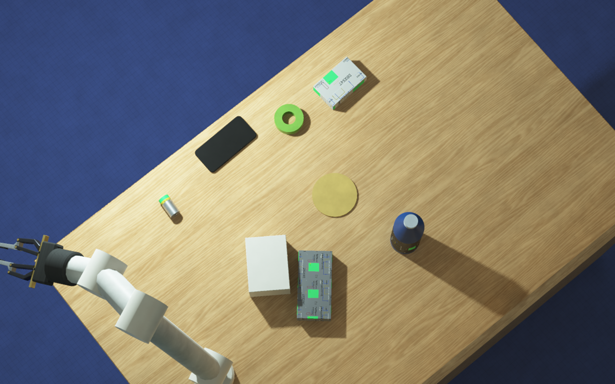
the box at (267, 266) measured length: 0.13 metres.
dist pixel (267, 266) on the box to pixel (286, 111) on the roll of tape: 0.38 metres.
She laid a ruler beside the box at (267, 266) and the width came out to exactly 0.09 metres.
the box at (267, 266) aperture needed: 0.09 metres.
